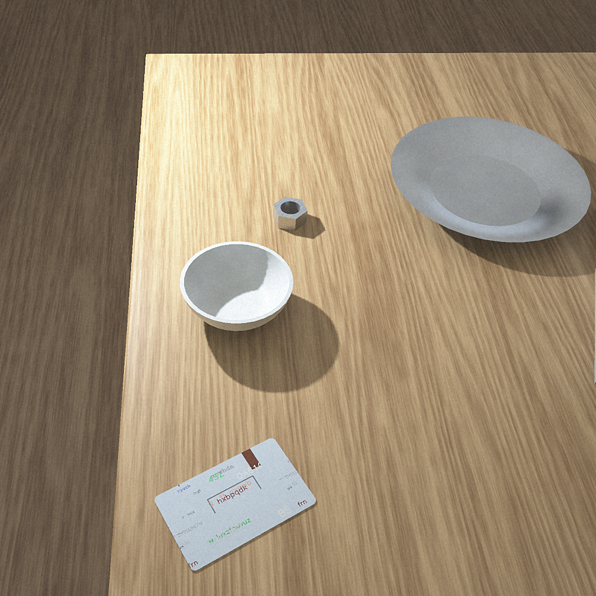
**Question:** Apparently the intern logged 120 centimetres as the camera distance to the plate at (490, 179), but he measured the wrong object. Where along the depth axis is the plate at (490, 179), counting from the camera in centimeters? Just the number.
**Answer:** 68.1

